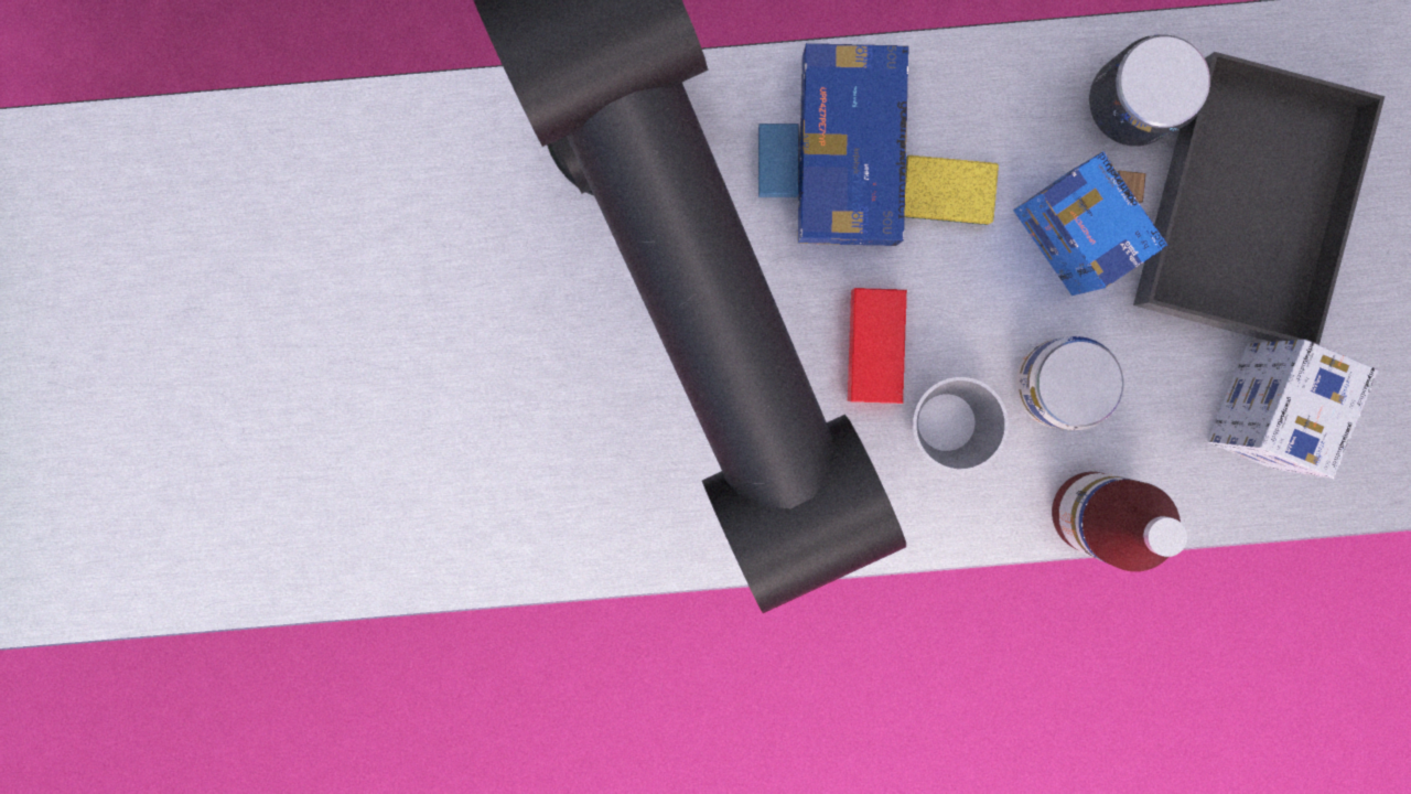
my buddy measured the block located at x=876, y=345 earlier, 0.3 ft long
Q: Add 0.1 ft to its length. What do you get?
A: It works out to 0.4 ft.
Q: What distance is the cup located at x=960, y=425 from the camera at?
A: Depth: 5.4 ft.
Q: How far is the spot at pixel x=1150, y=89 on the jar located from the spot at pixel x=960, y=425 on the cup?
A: I get 1 ft.
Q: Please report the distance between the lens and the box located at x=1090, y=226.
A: The camera is 4.9 ft from the box located at x=1090, y=226.
